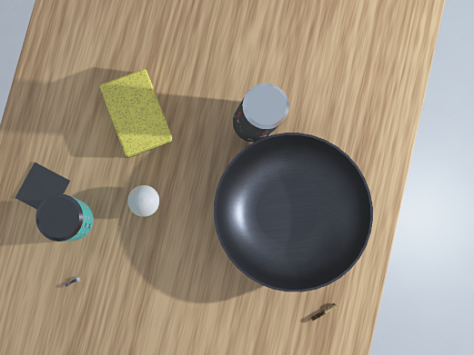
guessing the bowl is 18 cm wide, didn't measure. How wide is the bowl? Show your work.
Distance ≈ 94.8 cm
Edge pixels: (214, 212), (372, 212)
Apparent size = 372 − 214 = 158 px
Focal length ≈ 770 px
Real size = distance × apparent size / focal length = 94.8 × 158 / 770 = 19.5 cm
